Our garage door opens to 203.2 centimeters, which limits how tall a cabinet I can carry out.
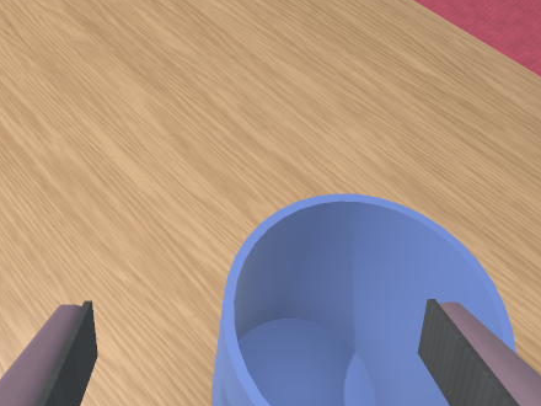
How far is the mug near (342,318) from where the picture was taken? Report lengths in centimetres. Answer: 23
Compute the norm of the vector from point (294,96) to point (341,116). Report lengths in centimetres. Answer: 3.6
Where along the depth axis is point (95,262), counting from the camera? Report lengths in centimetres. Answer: 25.2
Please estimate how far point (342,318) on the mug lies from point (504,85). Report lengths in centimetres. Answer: 24.7
